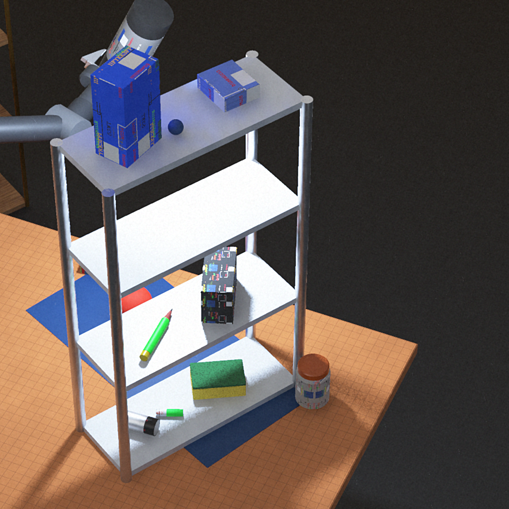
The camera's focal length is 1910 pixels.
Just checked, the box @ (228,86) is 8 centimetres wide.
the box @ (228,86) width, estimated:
8 centimetres.
